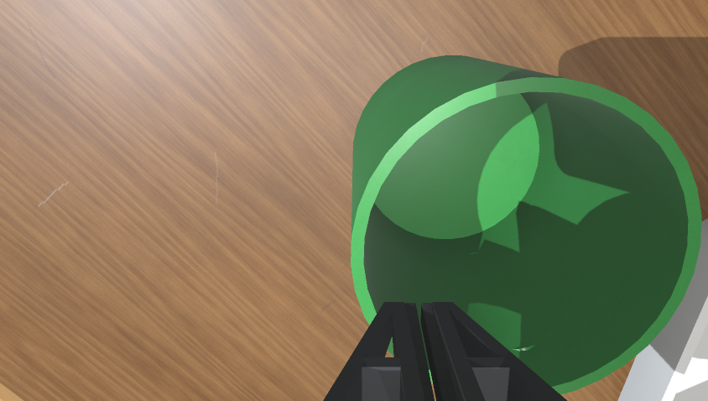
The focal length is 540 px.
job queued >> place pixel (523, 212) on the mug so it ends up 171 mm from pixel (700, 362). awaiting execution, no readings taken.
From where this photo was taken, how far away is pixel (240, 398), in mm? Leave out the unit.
264
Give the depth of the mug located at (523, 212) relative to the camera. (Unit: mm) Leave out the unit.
222
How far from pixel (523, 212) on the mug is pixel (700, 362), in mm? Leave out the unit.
121
